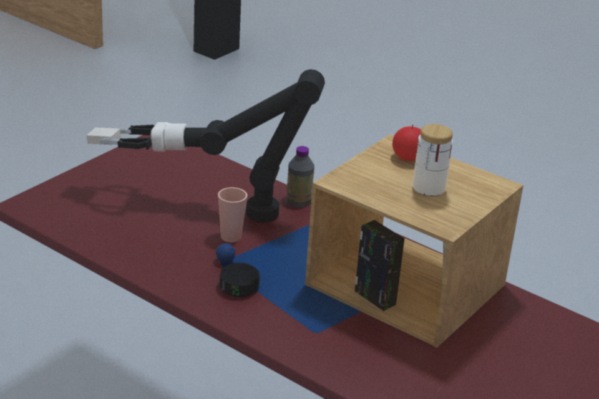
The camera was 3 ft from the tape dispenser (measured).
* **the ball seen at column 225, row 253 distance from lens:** 8 ft
